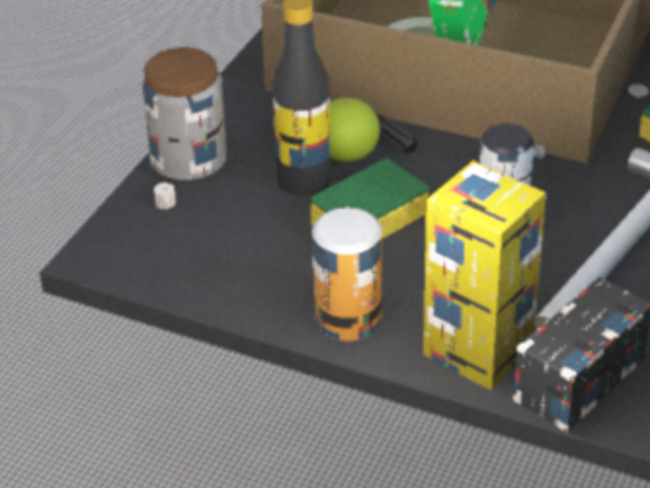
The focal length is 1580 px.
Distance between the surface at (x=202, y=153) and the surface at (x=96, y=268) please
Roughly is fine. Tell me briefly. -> I'd say 0.2 meters.
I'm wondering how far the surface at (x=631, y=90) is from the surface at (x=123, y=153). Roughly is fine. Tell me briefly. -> Straight line: 1.4 meters.
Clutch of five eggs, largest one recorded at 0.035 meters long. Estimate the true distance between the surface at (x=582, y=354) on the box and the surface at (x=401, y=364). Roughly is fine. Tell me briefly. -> I'd say 0.2 meters.
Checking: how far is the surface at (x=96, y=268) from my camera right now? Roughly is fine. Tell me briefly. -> About 1.7 meters from the camera.
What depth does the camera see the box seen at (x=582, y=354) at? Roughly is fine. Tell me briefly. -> Close to 1.4 meters.
